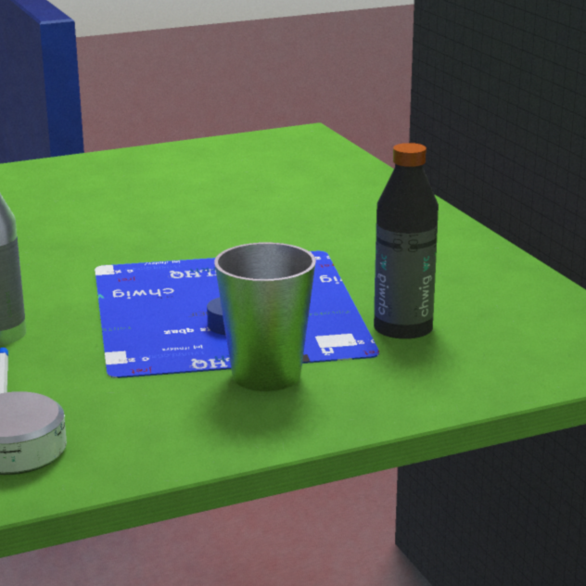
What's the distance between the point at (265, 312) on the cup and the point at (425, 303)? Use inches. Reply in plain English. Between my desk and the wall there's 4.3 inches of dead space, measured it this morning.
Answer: Straight line: 8 inches.
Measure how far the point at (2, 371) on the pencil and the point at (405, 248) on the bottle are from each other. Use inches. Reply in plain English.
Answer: That's roughly 15.2 inches.
